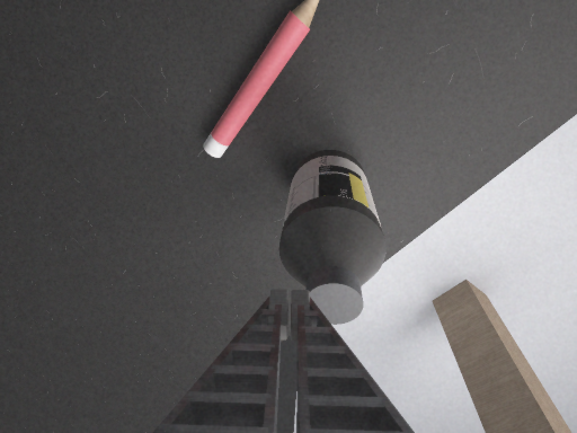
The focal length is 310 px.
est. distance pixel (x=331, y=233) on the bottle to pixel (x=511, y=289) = 64 inches
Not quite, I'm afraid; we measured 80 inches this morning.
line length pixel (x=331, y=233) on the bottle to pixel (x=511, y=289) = 80 inches
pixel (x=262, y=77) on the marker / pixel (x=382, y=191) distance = 7 inches
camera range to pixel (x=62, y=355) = 23 inches
